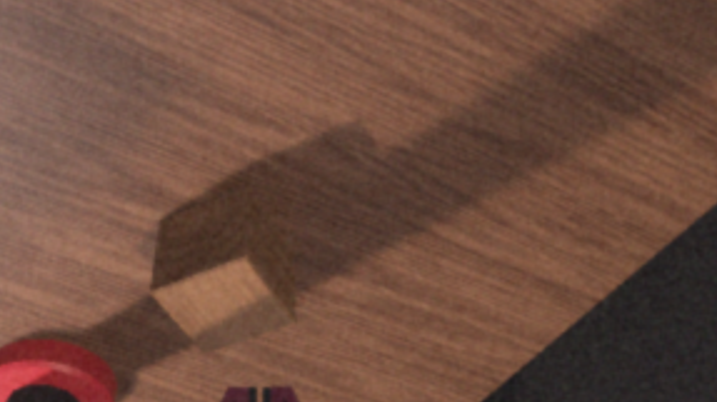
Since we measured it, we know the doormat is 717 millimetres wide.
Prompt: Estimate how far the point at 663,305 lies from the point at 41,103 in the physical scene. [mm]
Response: 571 millimetres

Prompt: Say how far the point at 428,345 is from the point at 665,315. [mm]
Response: They're about 297 millimetres apart.

